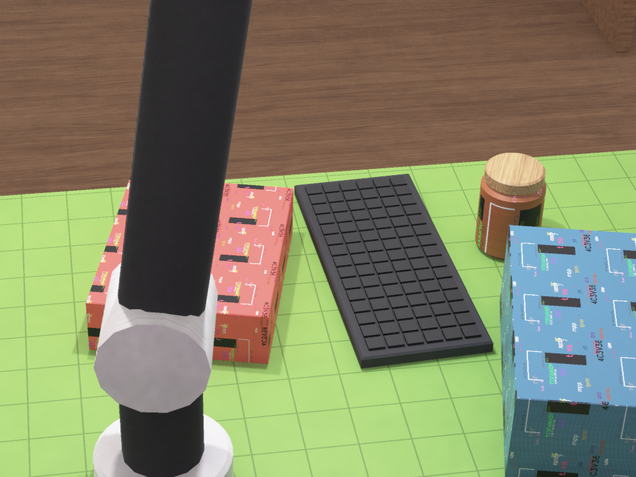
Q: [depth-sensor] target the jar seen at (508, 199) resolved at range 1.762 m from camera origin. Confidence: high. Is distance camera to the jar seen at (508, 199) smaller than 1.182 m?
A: nope
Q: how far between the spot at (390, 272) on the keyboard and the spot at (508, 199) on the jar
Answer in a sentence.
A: From the spot at (390, 272) on the keyboard to the spot at (508, 199) on the jar it is 0.159 m.
